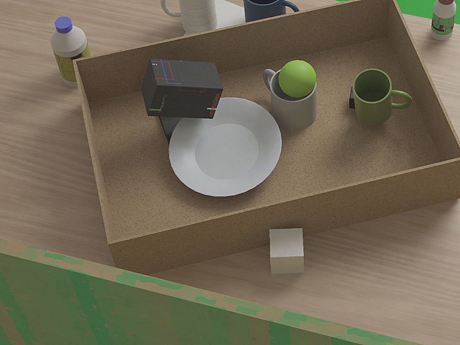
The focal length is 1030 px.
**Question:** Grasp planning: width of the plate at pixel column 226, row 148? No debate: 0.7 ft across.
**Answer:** 0.7 ft

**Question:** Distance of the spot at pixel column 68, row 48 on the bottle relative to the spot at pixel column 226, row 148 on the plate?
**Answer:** 1.2 ft

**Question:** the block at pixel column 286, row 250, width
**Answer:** 0.2 ft

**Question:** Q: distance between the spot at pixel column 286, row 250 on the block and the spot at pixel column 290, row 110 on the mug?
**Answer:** 1 ft

